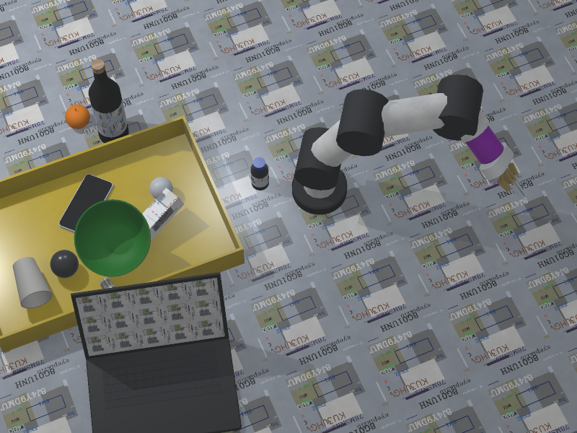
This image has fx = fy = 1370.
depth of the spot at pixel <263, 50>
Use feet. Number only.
11.7
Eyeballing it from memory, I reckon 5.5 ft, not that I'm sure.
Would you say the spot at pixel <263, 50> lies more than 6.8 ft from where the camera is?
yes
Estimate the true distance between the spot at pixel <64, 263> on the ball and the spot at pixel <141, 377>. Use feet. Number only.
1.1
